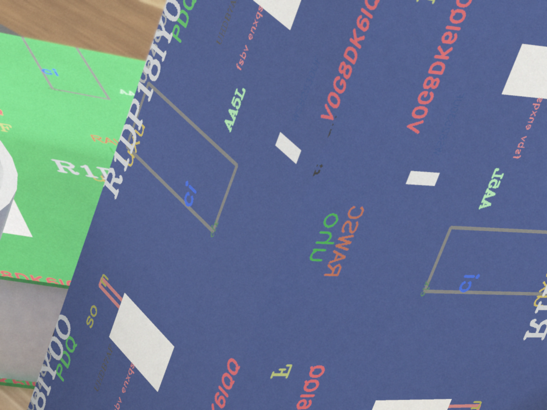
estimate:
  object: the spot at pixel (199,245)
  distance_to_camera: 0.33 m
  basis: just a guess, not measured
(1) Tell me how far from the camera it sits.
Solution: Roughly 0.424 m
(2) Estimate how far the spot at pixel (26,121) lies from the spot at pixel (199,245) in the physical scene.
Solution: Roughly 0.22 m
